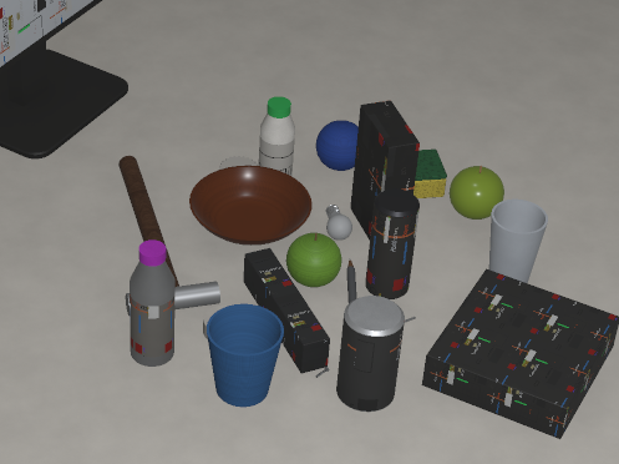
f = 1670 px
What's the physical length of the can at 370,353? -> close to 0.13 m
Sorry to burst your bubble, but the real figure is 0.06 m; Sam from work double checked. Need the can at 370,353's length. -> 0.06 m, going by the figure you gave.
